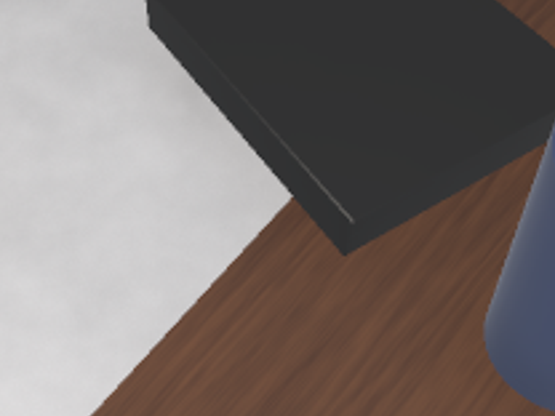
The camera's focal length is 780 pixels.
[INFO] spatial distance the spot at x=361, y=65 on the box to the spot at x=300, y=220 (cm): 7.6
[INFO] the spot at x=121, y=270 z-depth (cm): 34
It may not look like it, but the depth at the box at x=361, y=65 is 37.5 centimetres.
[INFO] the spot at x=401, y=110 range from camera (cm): 36.1
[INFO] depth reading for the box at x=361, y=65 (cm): 37.5
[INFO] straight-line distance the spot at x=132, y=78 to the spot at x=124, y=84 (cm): 0.5
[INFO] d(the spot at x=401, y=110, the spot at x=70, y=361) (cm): 17.9
